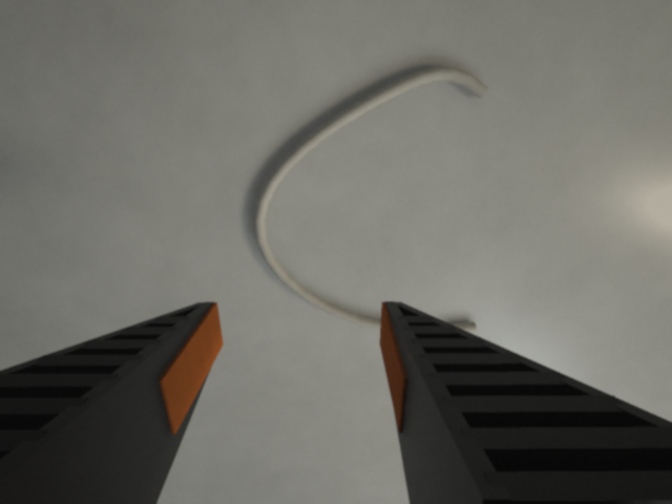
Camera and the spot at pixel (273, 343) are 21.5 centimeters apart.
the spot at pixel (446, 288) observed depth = 20.3 centimeters.
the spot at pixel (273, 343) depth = 21.5 centimeters.
